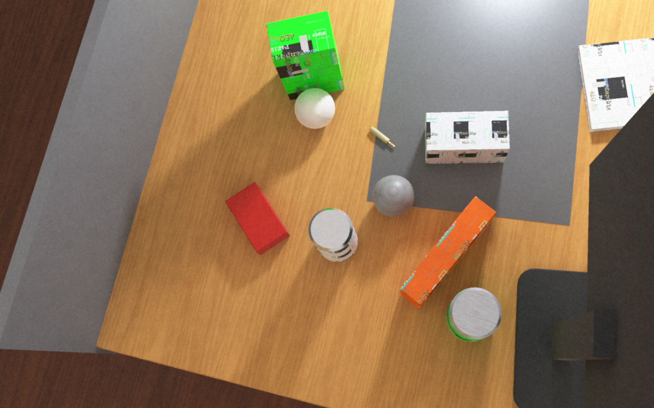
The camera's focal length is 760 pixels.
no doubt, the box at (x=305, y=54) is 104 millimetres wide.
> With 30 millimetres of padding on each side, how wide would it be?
164 millimetres
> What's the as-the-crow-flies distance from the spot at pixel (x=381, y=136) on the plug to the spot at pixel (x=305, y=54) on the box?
226 millimetres
